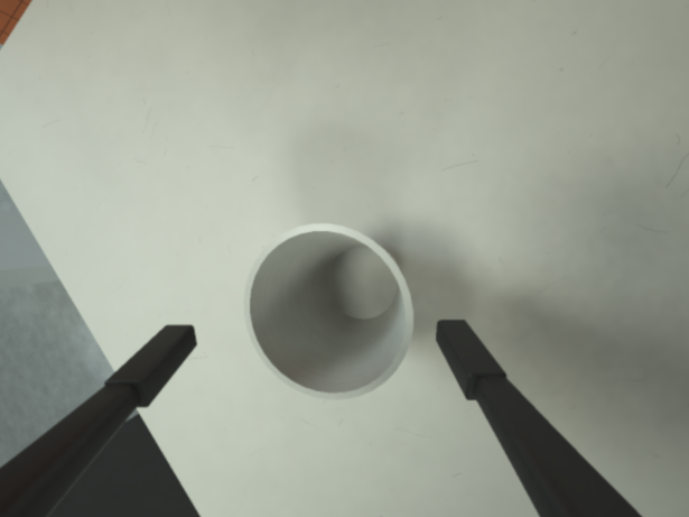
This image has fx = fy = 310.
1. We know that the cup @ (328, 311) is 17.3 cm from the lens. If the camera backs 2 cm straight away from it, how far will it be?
19.3 cm
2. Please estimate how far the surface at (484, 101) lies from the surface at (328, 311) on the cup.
13.6 cm
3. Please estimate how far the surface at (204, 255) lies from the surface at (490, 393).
19.2 cm
